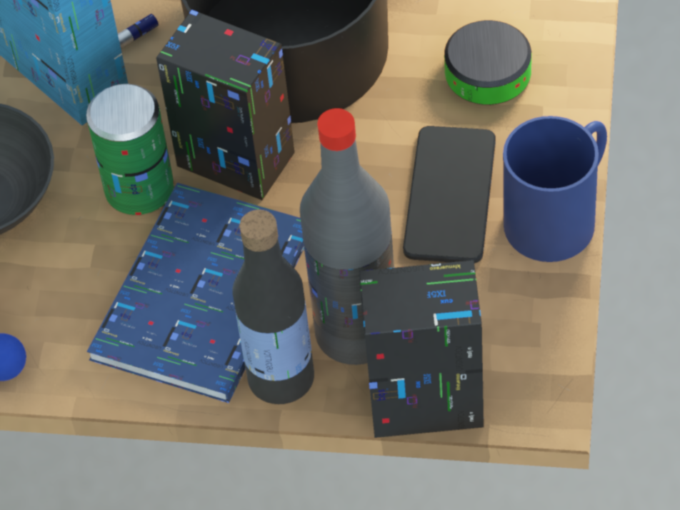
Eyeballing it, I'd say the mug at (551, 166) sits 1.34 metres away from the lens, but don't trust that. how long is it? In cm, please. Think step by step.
Distance from the camera ≈ 212.6 cm
Edge pixels: (542, 260), (558, 116)
Span in pixels = sqrt((558 - 542)^2 + (260 - 116)^2) = 145 px
Focal length ≈ 2330 px
True span = distance from the camera * span in pixels / focal length = 212.6 * 145 / 2330 = 13.2 cm
